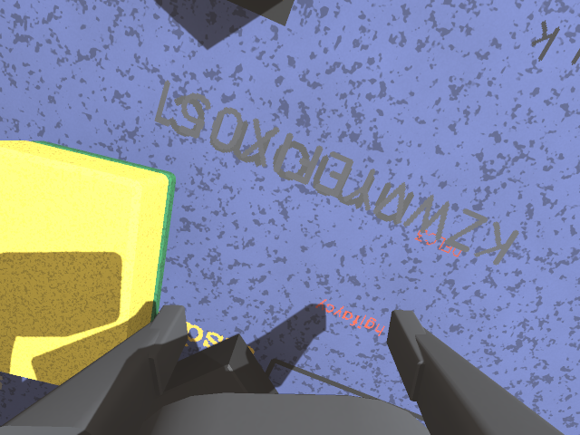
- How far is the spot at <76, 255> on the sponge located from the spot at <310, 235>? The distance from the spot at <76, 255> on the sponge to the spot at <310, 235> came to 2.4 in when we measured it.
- 2.4 in.
